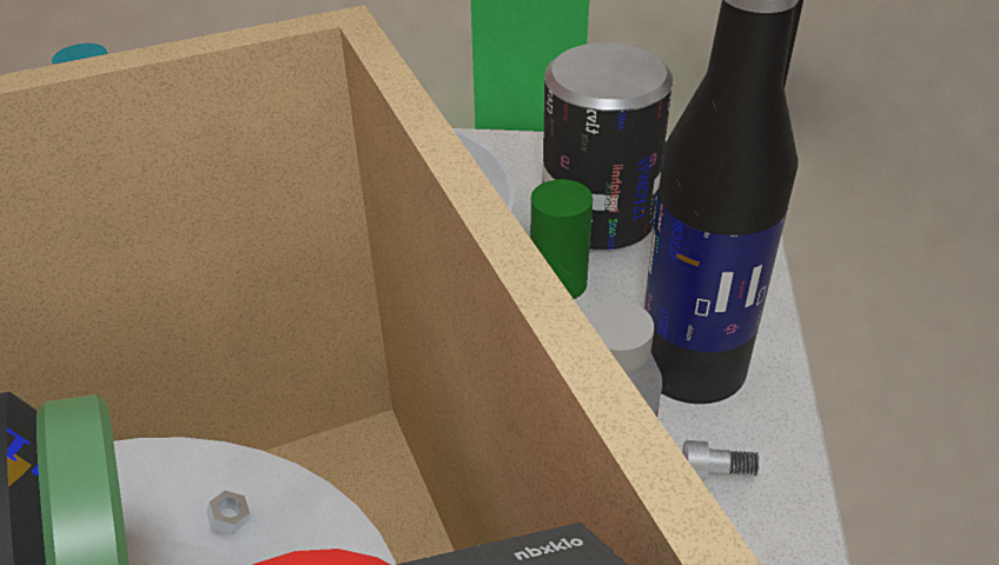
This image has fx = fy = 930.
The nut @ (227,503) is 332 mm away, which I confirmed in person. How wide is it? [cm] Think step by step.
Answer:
Distance from the camera: about 33.2 cm (given)
Edges: (207, 506), (246, 517)
Size in the image = sqrt((246 - 207)^2 + (517 - 506)^2) = 41 px
Actual size = distance from the camera * size in the image / focal length = 33.2 * 41 / 930 = 1.5 cm
